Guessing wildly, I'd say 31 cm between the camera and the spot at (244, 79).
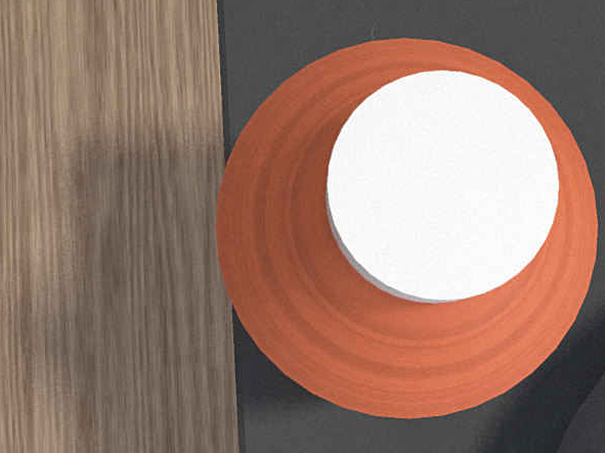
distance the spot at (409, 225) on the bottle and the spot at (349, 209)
approximately 0.8 cm
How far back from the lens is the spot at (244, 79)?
approximately 37.7 cm
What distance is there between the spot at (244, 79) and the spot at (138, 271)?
approximately 77.2 cm
